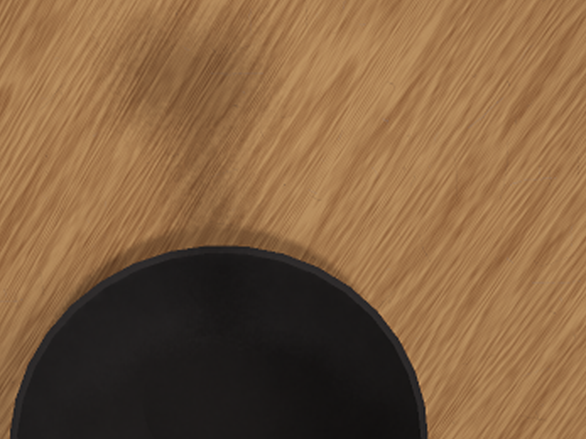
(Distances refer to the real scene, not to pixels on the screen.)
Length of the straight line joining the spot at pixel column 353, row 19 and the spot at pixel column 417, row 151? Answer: That's roughly 6.8 cm.
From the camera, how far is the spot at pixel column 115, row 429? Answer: Approximately 30.3 cm.
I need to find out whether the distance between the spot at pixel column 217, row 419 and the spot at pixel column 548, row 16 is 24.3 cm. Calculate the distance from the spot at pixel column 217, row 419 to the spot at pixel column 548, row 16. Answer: I get 24.7 cm.
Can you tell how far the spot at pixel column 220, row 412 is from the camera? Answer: Close to 31.6 cm.
